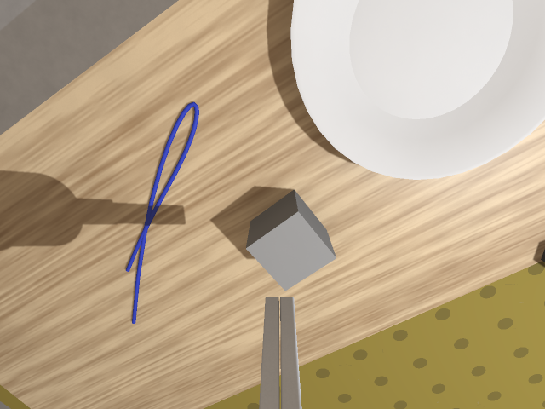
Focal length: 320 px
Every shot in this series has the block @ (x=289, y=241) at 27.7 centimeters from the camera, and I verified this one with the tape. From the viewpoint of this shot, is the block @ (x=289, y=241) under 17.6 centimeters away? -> Nope
